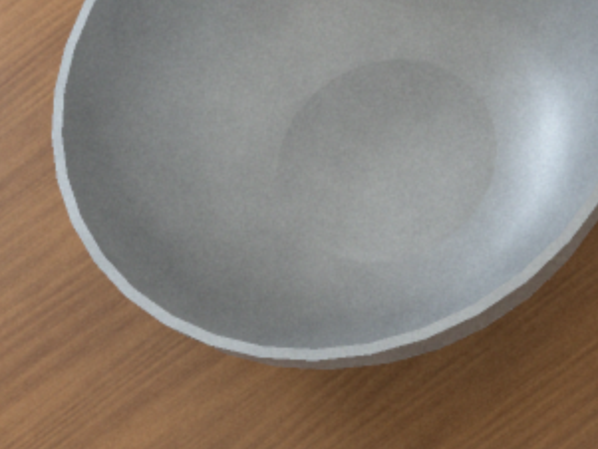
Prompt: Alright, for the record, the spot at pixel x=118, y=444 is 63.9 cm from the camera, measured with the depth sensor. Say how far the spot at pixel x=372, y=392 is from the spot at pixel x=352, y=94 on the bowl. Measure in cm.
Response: 10.8 cm

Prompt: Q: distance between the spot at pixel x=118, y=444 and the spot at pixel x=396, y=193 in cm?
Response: 12.4 cm

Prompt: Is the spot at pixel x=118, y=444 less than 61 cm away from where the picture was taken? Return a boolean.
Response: False

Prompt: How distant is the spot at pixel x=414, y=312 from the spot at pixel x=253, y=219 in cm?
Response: 7.2 cm

